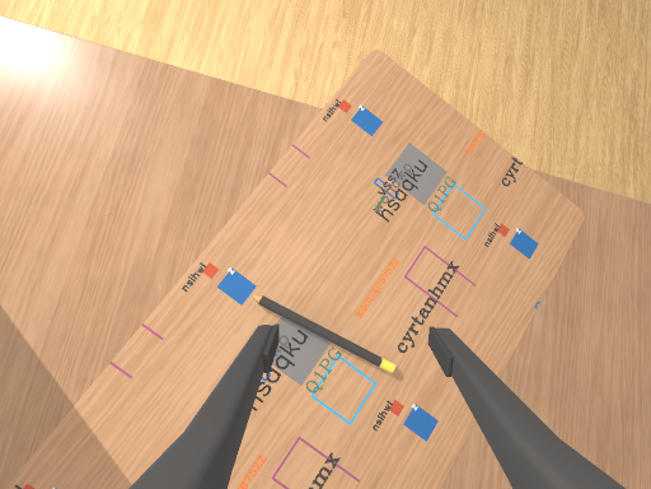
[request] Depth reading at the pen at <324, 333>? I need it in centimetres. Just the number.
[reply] 25.8
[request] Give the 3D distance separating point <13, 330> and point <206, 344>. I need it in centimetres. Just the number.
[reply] 13.2
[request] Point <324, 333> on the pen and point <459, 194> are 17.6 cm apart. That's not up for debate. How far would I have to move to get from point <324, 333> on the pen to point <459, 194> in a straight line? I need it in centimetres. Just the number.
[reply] 17.6
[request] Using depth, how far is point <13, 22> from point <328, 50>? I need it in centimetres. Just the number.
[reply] 96.8
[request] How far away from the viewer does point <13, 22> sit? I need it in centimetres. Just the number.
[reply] 26.2
